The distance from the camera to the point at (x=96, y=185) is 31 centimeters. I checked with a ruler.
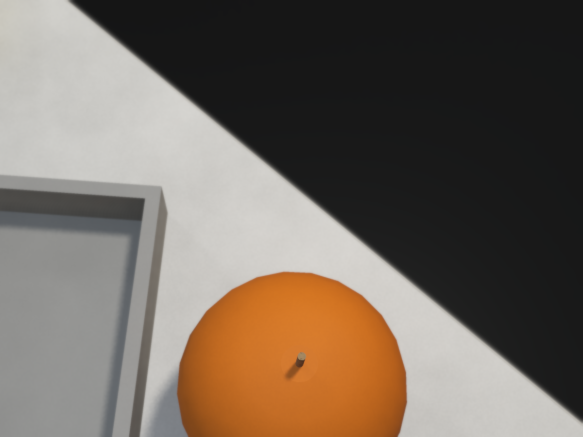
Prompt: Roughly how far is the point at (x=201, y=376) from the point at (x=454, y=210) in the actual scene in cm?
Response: Approx. 110.7 centimeters

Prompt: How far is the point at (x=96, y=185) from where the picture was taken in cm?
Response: 31 centimeters

